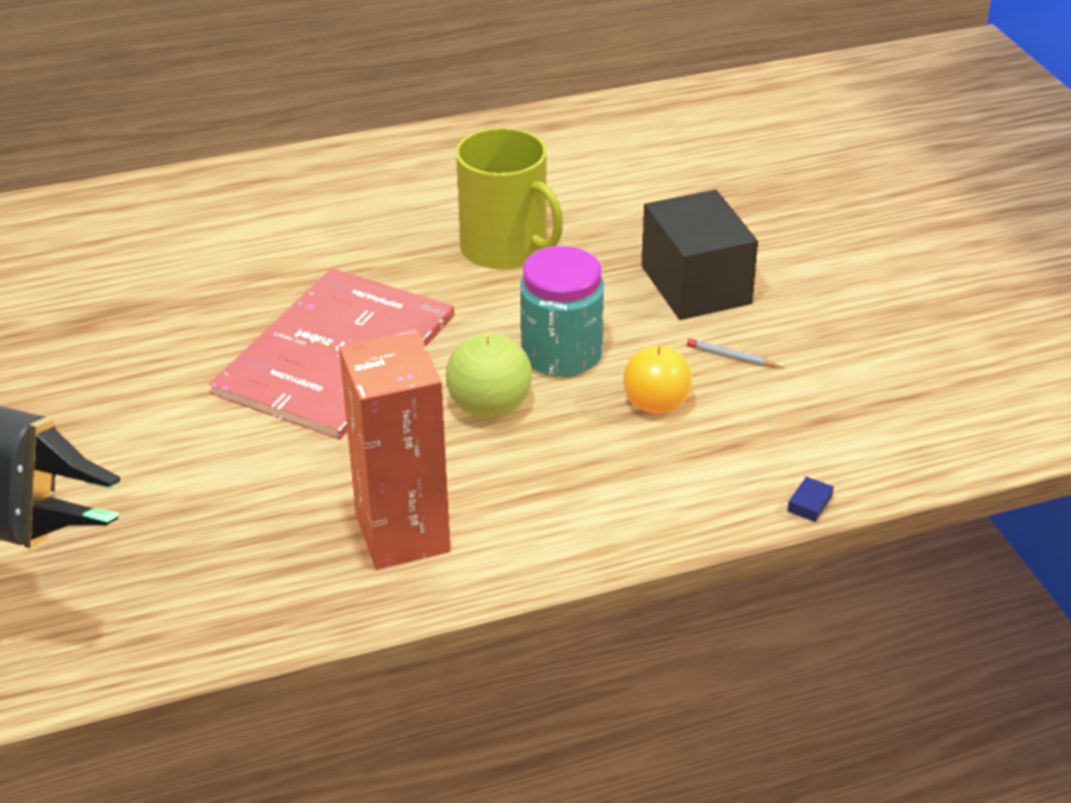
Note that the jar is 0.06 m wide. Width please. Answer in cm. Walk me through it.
Real span ≈ 6.0 cm (your figure)
No estimate is needed, so the answer is 6.0 cm.
